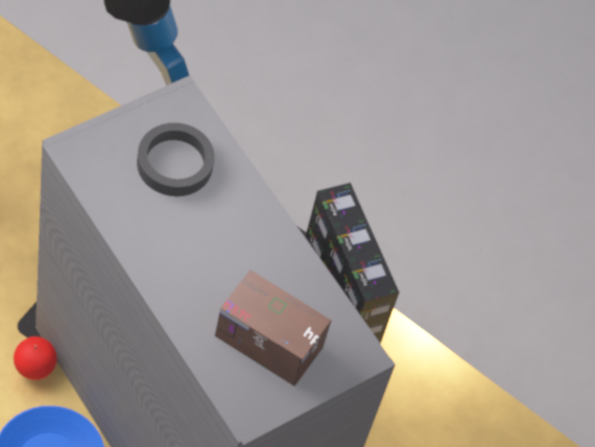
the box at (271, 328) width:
13 centimetres
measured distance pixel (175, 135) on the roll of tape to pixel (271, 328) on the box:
34 centimetres
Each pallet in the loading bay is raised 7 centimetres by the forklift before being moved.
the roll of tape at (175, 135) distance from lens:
254 centimetres
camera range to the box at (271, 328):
234 centimetres
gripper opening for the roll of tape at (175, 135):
10 centimetres
